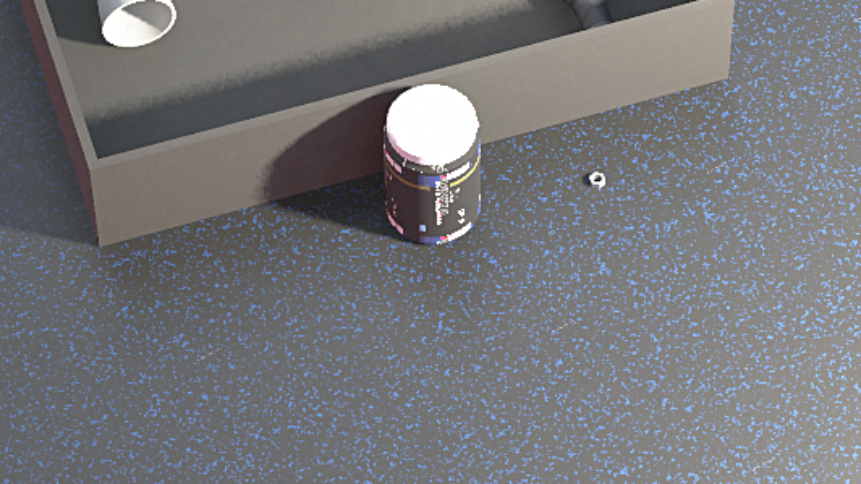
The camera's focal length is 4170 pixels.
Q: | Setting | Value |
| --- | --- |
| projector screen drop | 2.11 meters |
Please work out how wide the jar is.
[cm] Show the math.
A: Depth ≈ 366.3 cm
Edge pixels: (384, 164), (479, 164)
Size in the image = 479 - 384 = 95 px
Real size = depth × size in the image / focal length = 366.3 × 95 / 4170 = 8.3 cm
